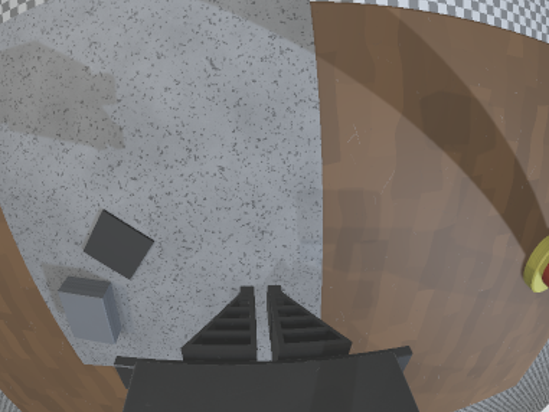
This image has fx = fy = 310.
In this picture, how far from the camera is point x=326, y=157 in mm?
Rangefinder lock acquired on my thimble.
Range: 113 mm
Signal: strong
257
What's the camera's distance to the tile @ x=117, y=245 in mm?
266
